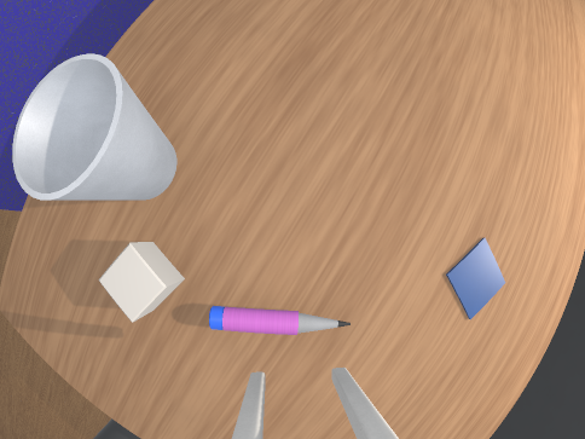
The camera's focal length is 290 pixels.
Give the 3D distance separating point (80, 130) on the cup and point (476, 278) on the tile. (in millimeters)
296 mm
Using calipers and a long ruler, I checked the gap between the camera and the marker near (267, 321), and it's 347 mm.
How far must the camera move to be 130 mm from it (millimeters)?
217 mm
